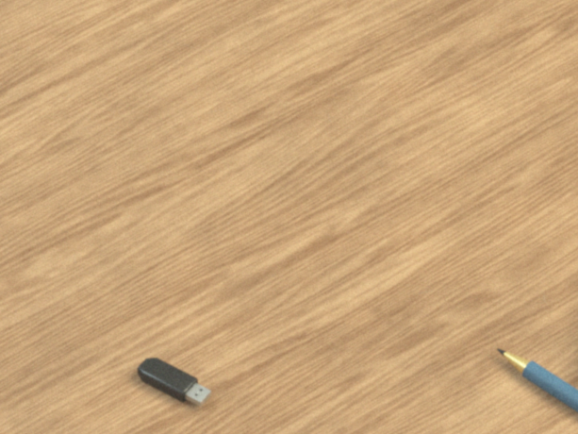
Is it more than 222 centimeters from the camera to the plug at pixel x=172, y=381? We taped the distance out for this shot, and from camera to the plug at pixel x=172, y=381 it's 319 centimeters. yes
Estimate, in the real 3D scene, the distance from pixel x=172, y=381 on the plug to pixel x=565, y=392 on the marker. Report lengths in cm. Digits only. 30
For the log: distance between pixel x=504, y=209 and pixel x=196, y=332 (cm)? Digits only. 29
